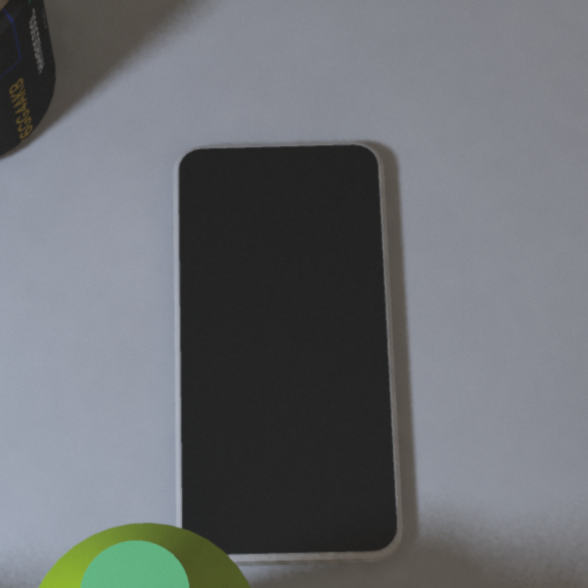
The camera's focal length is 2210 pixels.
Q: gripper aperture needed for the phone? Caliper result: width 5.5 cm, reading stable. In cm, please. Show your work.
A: Real size = 5.5 cm, as given
Answer: 5.5 cm
